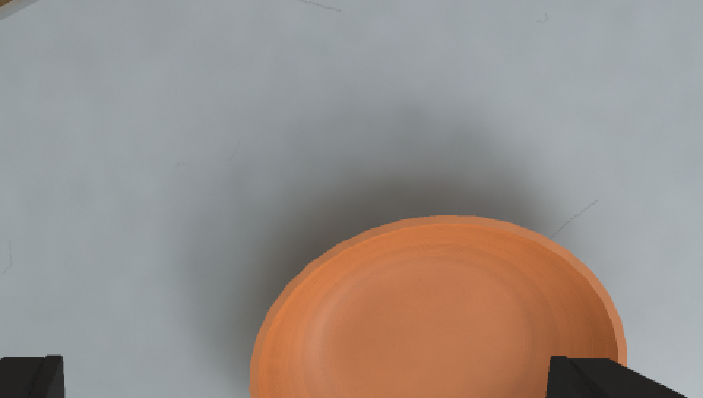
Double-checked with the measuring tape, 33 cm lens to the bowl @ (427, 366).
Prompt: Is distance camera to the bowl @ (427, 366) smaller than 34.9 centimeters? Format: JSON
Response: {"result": true}

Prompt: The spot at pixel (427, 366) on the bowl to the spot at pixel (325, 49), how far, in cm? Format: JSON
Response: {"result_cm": 12.5}

